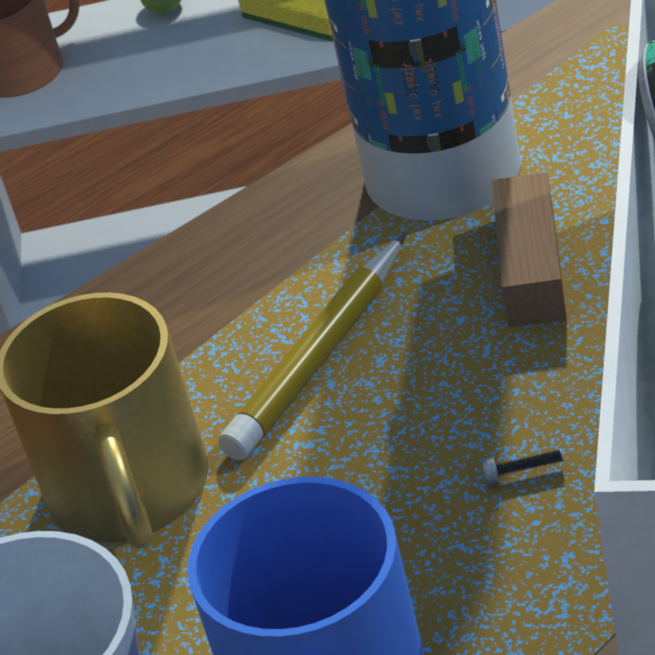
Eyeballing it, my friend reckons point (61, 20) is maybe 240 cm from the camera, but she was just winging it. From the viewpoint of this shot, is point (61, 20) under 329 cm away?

yes

